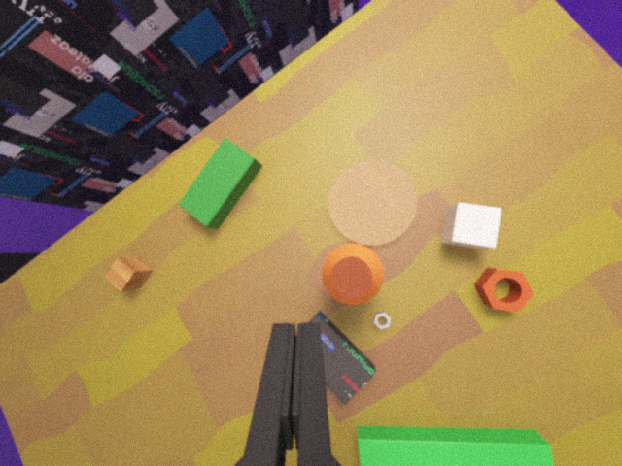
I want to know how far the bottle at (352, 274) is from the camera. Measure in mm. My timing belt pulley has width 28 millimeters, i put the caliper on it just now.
188
